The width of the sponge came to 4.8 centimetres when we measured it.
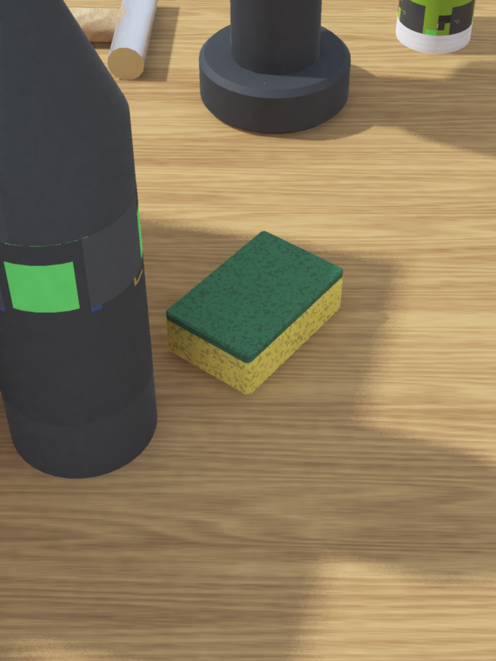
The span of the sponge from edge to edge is 4.8 centimetres.
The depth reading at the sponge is 45.1 centimetres.
